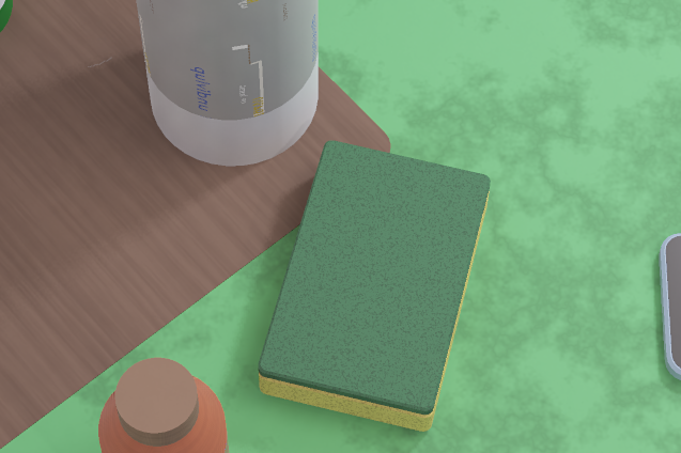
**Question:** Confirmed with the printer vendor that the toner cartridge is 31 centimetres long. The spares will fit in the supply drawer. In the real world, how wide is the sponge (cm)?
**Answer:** 7.5 centimetres

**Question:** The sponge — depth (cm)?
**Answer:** 86.1 centimetres

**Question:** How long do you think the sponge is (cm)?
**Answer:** 11.6 centimetres

